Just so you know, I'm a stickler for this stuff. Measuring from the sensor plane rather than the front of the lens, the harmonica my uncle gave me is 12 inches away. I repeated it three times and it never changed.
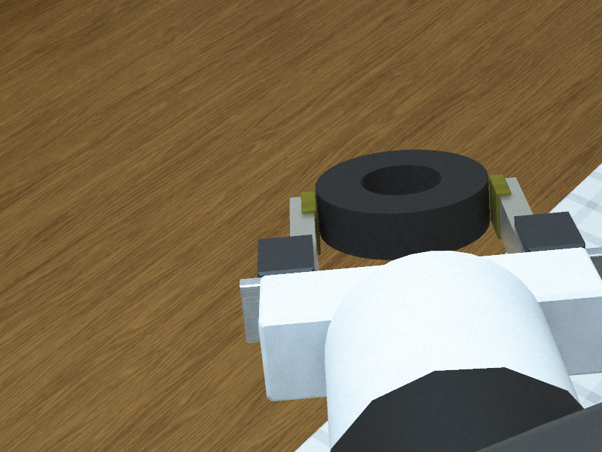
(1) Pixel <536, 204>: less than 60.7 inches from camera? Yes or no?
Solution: No.
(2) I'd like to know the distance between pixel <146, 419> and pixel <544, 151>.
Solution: My estimate is 33.3 inches.
